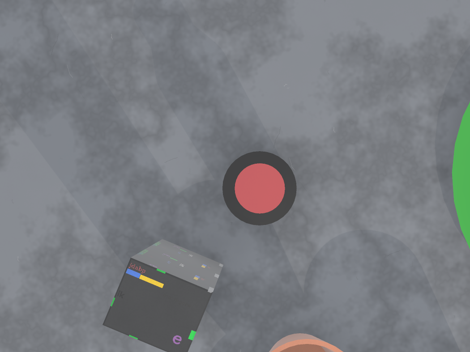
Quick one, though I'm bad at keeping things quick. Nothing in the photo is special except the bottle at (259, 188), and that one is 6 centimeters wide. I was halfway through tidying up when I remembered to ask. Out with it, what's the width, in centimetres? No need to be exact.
6 centimeters wide.
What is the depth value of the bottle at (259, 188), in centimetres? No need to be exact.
It's 79 centimeters away.
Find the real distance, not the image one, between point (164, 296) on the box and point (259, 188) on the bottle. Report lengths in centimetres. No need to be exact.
Straight line: 14 centimeters.
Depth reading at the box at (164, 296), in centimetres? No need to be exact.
69 centimeters from the camera.
